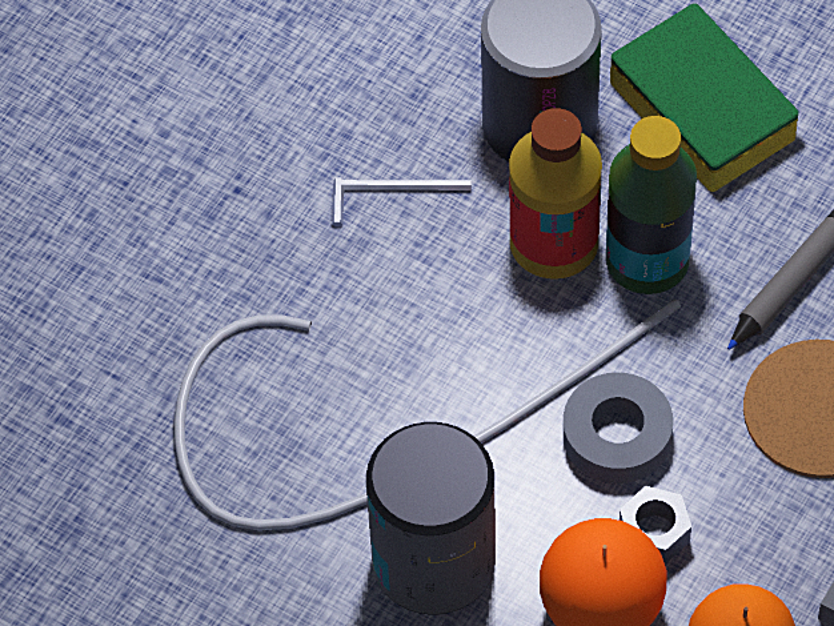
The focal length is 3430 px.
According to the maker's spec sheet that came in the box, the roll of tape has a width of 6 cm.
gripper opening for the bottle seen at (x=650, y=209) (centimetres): 5
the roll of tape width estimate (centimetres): 6
